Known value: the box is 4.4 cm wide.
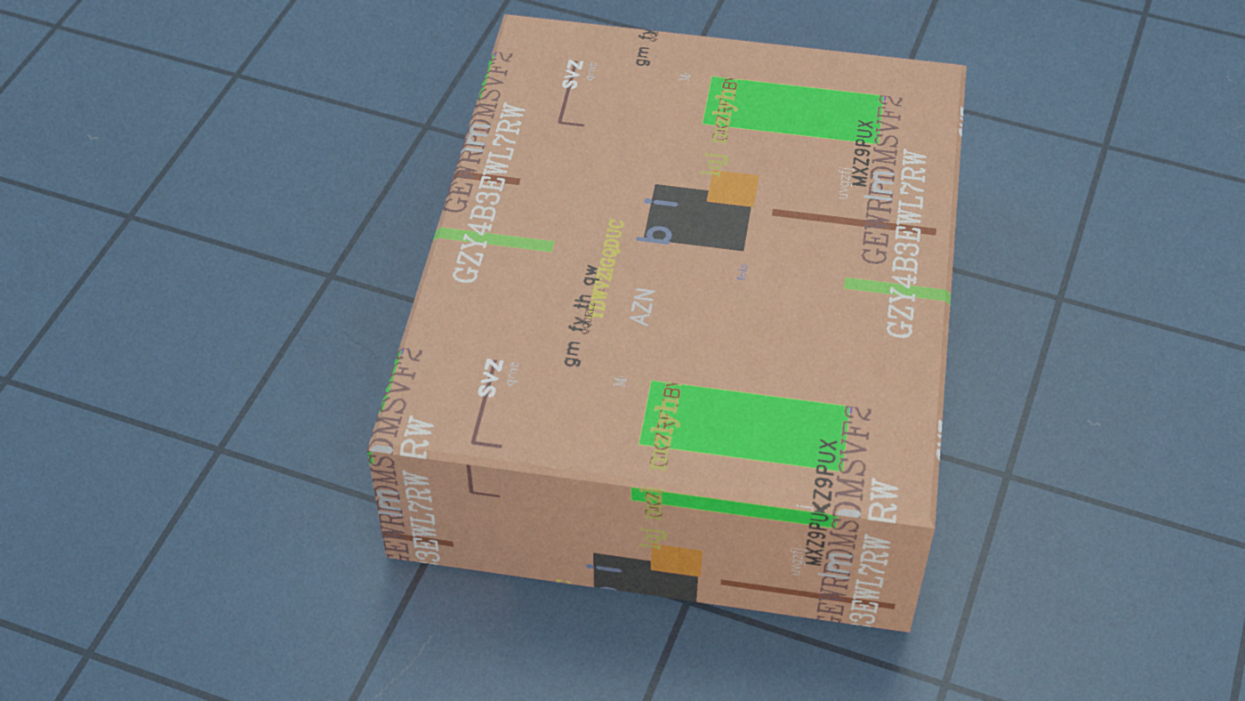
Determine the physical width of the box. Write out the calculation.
Actual size ≈ 4.4 cm (your figure)
There's nothing to calculate: the width is 4.4 cm.
